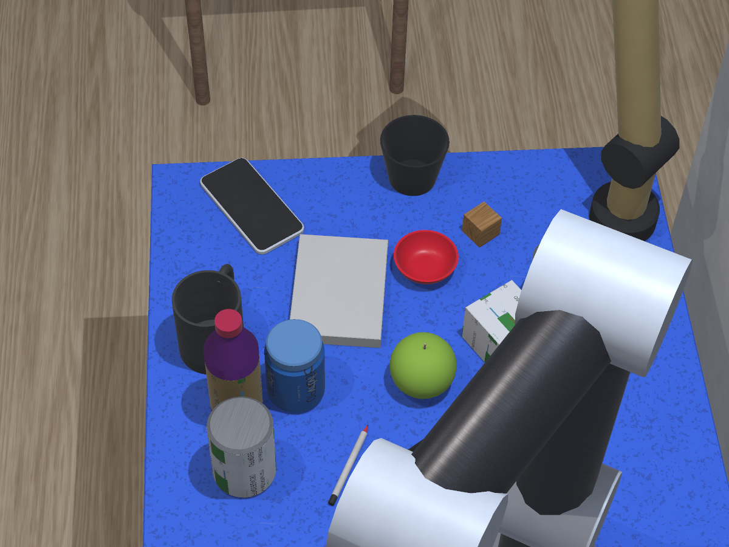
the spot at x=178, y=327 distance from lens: 1.76 m.
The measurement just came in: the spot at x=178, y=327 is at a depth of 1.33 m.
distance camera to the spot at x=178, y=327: 1.33 m.
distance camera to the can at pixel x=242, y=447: 1.23 m.
